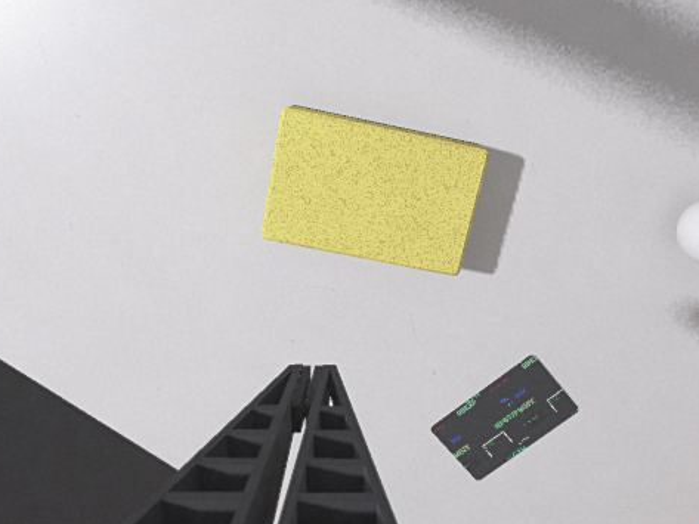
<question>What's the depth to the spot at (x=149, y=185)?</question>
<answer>about 37 centimeters</answer>
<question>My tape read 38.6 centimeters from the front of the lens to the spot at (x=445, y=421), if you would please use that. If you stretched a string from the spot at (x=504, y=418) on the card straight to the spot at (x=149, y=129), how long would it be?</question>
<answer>about 27.1 centimeters</answer>
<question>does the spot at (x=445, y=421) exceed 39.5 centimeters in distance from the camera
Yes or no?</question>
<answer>no</answer>
